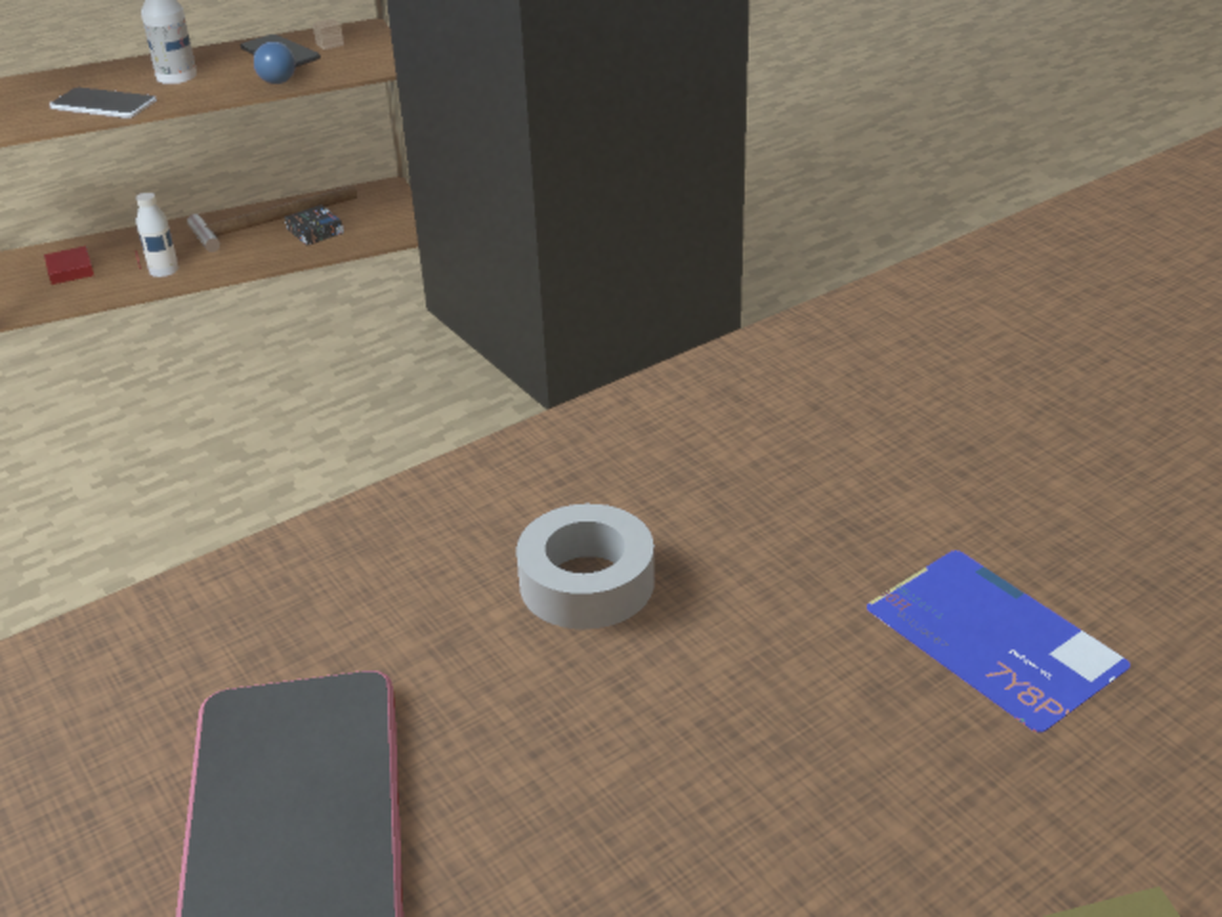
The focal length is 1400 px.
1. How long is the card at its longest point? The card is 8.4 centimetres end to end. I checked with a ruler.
8.4 centimetres
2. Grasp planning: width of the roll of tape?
Around 5.3 centimetres
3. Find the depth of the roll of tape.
Around 53.5 centimetres
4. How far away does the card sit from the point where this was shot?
Around 53.1 centimetres
